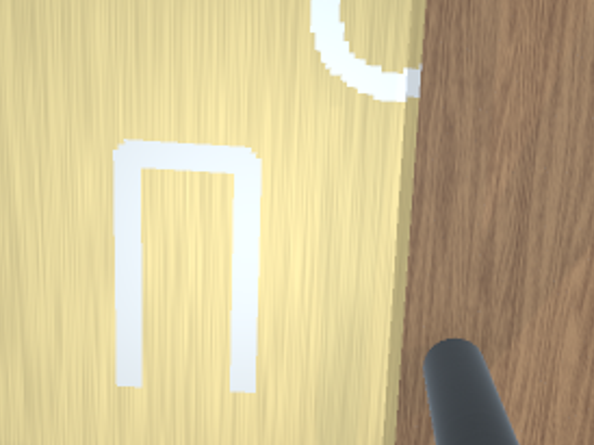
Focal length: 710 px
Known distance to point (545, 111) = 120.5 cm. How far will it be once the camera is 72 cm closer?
48.5 cm
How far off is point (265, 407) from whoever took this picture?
13.9 cm
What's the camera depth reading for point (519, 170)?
122.7 cm
